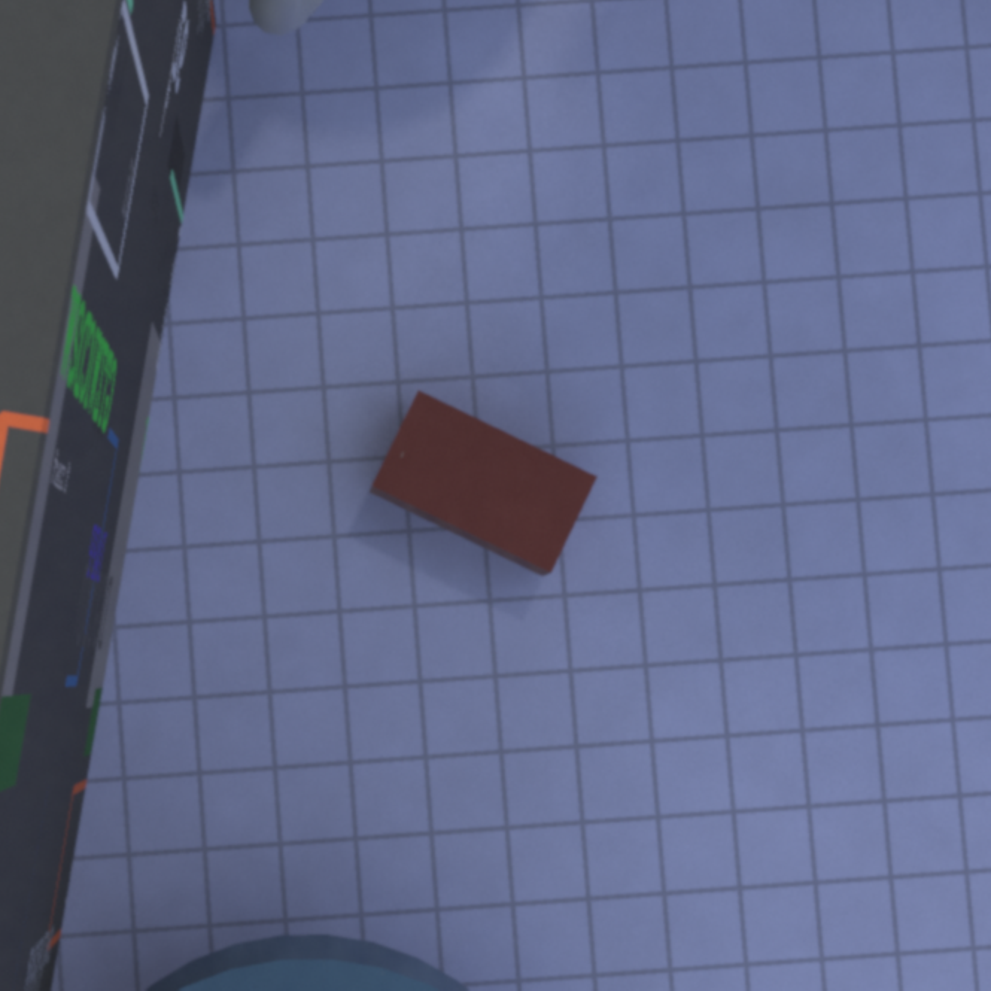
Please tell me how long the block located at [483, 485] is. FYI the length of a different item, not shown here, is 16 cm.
4 cm

